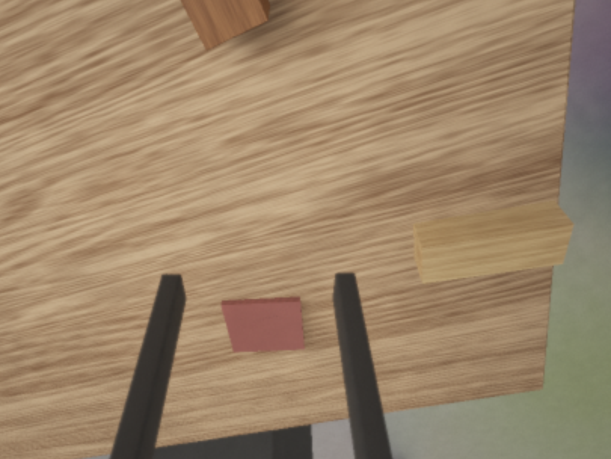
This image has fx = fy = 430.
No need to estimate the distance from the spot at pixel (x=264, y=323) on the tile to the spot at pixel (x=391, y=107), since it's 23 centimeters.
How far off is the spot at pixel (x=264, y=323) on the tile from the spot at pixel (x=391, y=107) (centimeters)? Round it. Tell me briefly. I'll go with the given 23 centimeters.
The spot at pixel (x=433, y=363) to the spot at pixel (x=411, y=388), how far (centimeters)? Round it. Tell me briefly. It comes to 5 centimeters.
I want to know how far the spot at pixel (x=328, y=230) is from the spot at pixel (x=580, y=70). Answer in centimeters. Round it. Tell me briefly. It comes to 122 centimeters.
